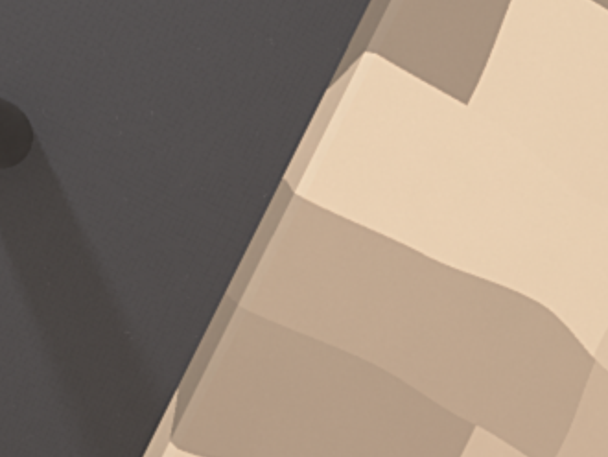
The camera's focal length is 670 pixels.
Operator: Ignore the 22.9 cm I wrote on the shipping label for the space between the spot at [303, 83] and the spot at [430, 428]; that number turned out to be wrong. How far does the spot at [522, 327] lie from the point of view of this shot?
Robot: Looks like 15.8 cm.
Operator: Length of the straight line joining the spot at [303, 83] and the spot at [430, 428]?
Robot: Straight line: 85.3 cm.
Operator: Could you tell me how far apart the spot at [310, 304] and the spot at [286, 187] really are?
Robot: Estimated: 3 cm.
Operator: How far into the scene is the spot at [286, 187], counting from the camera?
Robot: Around 16.1 cm.
